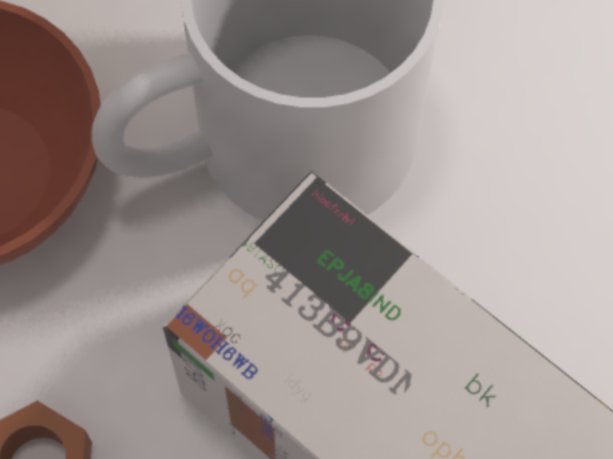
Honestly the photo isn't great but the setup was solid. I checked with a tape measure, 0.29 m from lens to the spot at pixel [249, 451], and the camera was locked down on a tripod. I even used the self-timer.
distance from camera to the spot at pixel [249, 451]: 0.29 m
